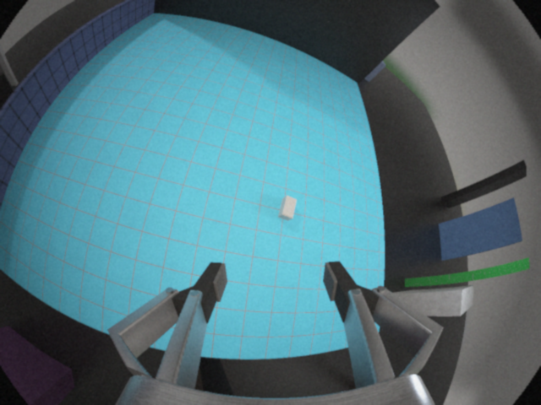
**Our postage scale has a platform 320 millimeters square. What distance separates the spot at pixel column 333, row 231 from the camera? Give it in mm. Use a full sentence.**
The spot at pixel column 333, row 231 sits about 362 millimeters away.

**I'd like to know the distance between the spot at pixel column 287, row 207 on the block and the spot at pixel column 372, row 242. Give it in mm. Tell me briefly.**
I get 233 millimeters.

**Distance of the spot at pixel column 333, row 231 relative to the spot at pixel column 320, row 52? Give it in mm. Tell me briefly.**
637 millimeters or so.

